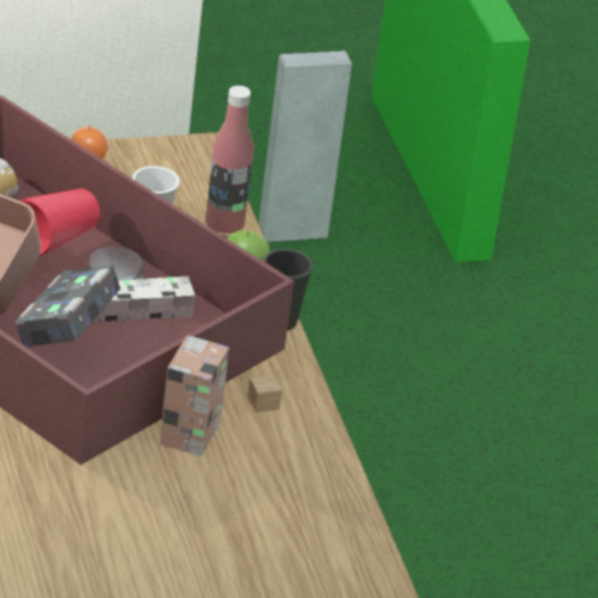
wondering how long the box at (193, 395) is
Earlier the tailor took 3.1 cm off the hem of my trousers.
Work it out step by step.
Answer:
Depth ≈ 402.3 cm
Edge pixels: (187, 452), (200, 340)
Apparent size = √((200 − 187)² + (452 − 340)²) = 113 px
Focal length ≈ 3000 px
Physical size = depth × apparent size / focal length = 402.3 × 113 / 3000 = 15.2 cm
